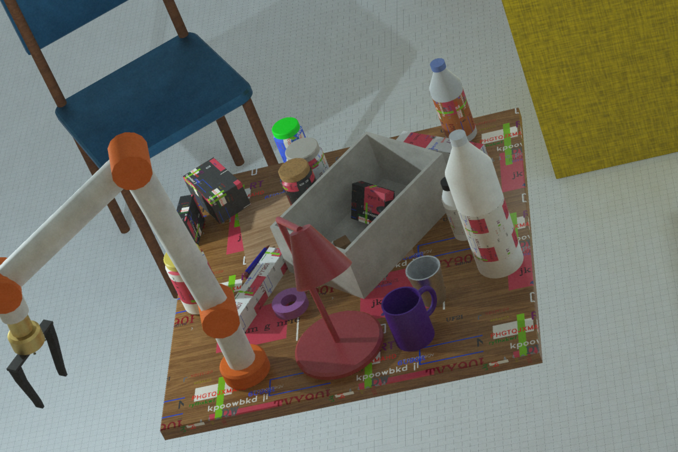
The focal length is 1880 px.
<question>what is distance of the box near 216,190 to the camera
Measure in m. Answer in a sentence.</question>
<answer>Along the camera's viewing axis, the box near 216,190 is 3.9 metres out.</answer>
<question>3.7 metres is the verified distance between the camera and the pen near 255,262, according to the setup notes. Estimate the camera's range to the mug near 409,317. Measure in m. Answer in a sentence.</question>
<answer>The distance from the camera to the mug near 409,317 is 3.3 metres.</answer>
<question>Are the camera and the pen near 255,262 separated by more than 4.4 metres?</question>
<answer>No.</answer>
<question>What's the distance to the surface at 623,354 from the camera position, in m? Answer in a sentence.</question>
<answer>The surface at 623,354 is at a depth of 4.3 metres.</answer>
